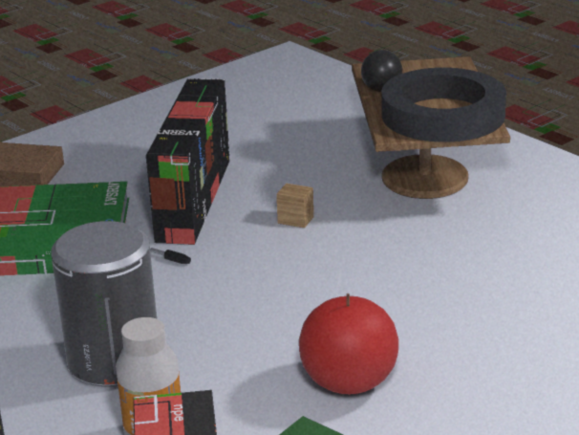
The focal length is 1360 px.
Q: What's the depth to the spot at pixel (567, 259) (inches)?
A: approx. 46.9 in
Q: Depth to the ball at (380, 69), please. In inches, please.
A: approx. 50.4 in
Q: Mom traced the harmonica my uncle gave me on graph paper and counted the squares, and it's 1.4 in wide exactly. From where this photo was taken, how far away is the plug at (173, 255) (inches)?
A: approx. 47.5 in
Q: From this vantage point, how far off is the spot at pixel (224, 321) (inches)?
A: approx. 44.2 in
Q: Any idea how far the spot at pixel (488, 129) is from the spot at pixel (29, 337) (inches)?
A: approx. 17.4 in
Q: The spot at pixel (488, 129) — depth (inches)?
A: approx. 47.8 in
